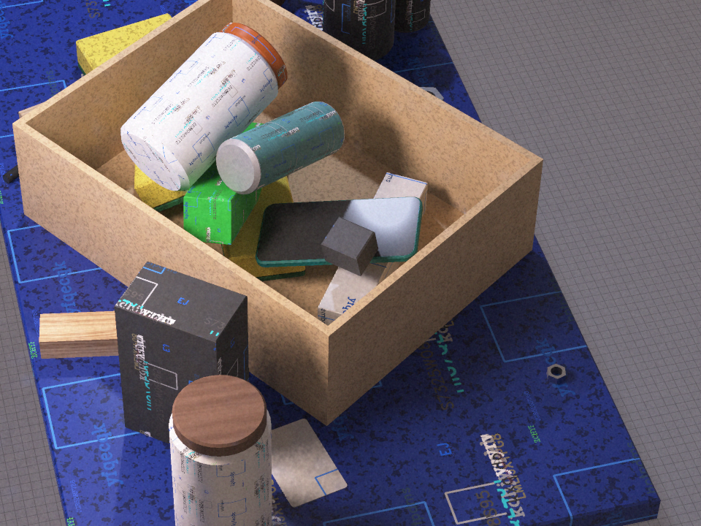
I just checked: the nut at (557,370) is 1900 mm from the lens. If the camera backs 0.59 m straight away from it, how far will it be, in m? It works out to 2.49 m.
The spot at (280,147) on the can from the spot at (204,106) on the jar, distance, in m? Going straight from the spot at (280,147) on the can to the spot at (204,106) on the jar covers 0.08 m.
